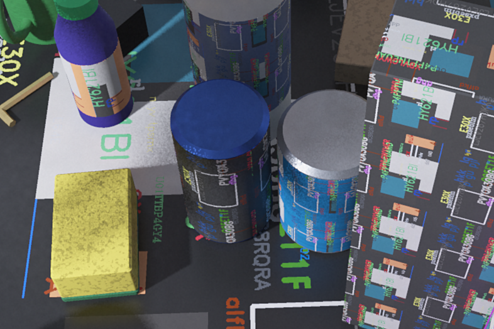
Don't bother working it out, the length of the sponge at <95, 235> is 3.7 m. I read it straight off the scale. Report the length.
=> About 3.7 in, going by the photo. Is 3.7 m a typo?
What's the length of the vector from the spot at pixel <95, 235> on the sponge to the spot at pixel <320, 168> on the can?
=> Roughly 6.8 in.
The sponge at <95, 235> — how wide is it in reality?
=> Roughly 2.3 in.
